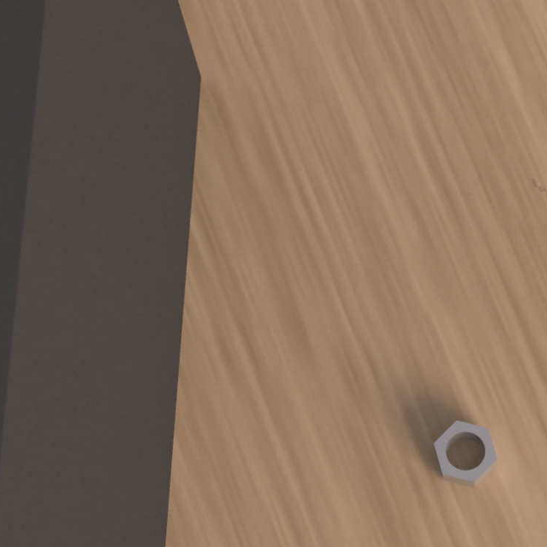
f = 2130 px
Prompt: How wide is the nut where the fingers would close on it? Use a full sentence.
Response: The nut measures 13 millimeters across.

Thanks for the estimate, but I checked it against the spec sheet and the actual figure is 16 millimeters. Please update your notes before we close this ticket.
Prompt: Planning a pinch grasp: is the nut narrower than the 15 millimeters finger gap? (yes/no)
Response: no

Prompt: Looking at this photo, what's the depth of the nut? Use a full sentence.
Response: The z-distance from the camera to the nut is 590 millimeters.

